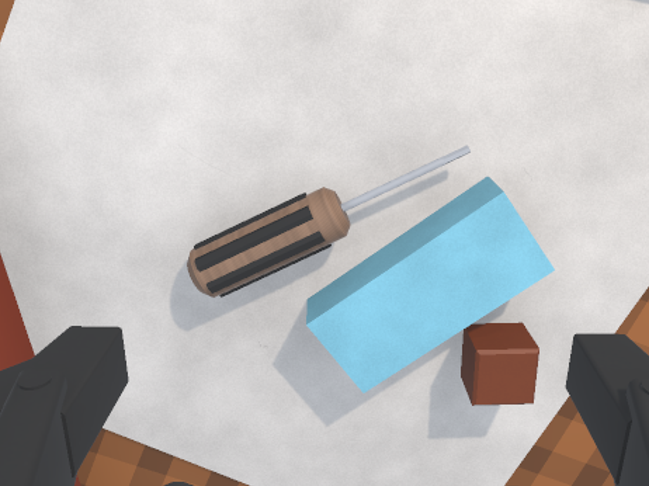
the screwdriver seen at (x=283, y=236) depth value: 9 in
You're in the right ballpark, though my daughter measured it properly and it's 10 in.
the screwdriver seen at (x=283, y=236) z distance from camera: 10 in
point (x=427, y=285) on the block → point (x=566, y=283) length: 3 in
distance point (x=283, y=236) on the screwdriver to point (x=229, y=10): 3 in
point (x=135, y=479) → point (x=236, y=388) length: 3 in
